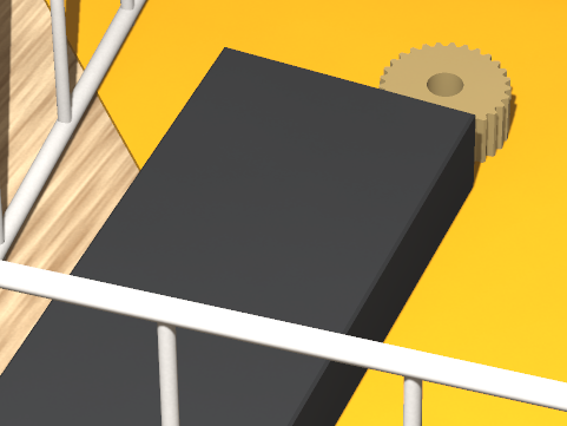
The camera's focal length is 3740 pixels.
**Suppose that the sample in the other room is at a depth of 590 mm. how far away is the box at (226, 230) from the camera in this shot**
About 927 mm from the camera.

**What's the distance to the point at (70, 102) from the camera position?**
I'd say 985 mm.

